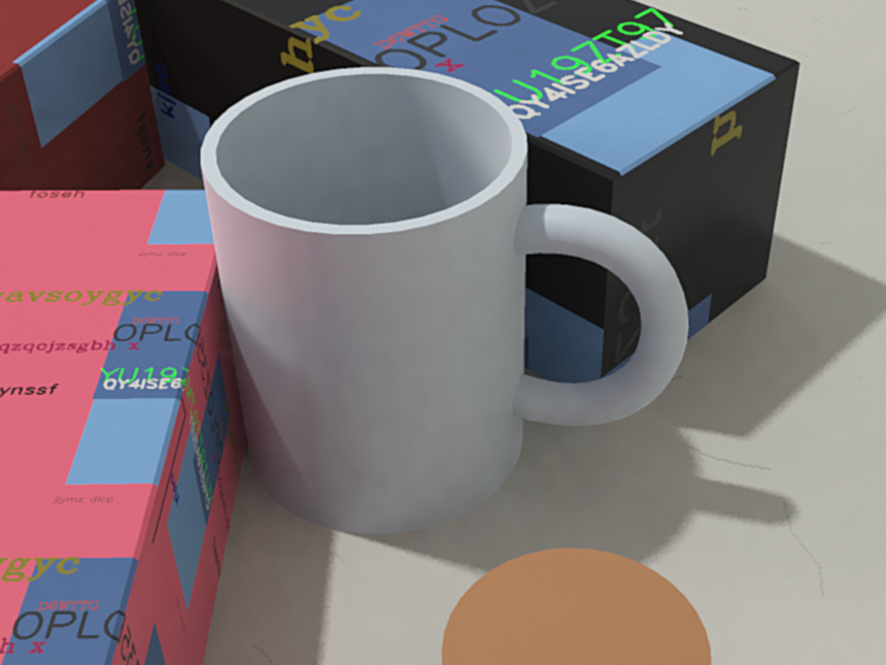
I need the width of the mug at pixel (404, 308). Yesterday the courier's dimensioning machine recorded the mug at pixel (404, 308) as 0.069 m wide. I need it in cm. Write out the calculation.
Real size = 6.9 cm (from the question)
No estimate is needed, so the answer is 6.9 cm.
